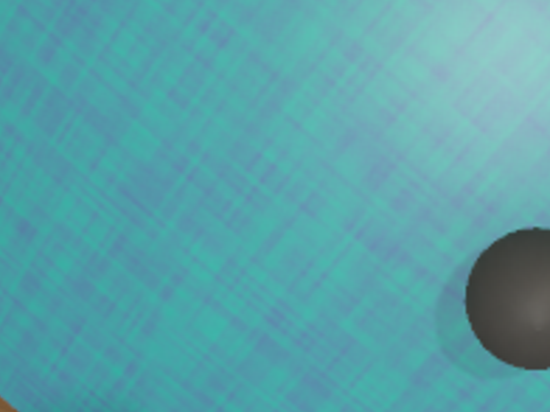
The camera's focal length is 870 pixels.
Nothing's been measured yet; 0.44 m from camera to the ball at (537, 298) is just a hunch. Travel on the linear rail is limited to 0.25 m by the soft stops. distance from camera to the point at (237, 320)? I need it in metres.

0.3 m

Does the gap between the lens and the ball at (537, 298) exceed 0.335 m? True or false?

False

